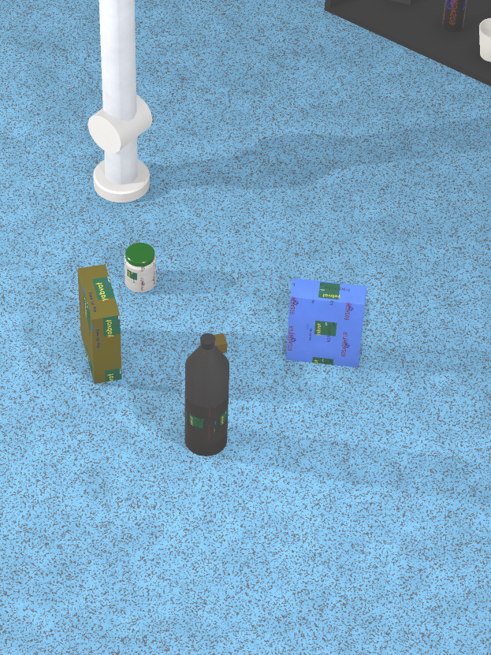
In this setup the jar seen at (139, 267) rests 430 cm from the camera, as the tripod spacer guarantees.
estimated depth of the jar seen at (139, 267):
430 cm
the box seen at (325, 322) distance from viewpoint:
414 cm
